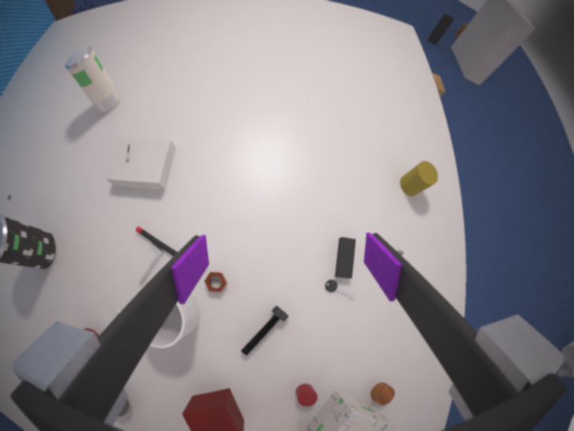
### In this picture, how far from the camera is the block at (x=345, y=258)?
About 337 mm

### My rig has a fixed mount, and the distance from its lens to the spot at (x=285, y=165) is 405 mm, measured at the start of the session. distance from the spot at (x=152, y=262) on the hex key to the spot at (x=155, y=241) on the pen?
About 33 mm

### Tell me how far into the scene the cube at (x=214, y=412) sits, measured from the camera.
About 245 mm

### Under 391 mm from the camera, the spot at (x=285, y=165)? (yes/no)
No

